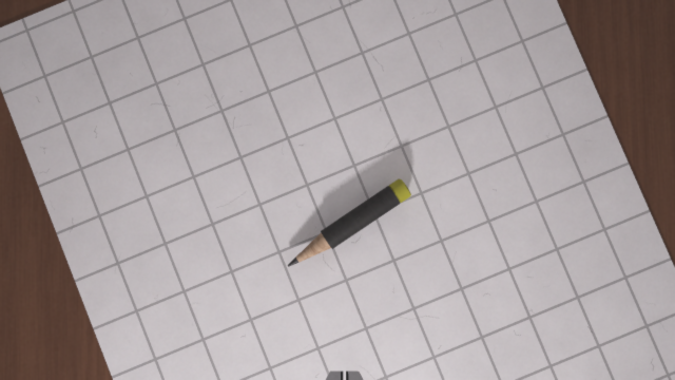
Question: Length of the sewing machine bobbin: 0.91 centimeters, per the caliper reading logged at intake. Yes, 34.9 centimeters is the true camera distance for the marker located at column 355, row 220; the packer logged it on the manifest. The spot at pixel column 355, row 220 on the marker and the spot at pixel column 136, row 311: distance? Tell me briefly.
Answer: I get 18.4 centimeters.

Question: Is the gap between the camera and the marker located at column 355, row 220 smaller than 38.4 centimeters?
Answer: yes

